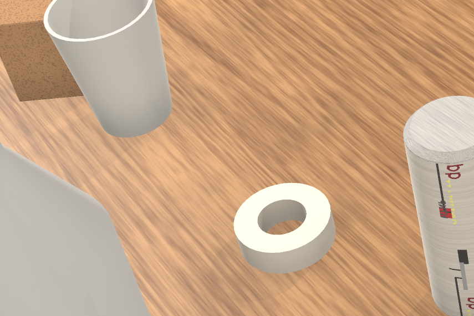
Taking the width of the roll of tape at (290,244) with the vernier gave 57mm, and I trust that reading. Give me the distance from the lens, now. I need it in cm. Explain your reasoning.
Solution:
Real size ≈ 5.7 cm, as given
Opposite edges: (238, 243), (331, 213)
Size in the image = √((331 - 238)² + (243 - 213)²) = 98 px
Focal length ≈ 1330 px
Depth = focal length · real size / size in the image = 1330 · 5.7 / 98 = 77.4 cm
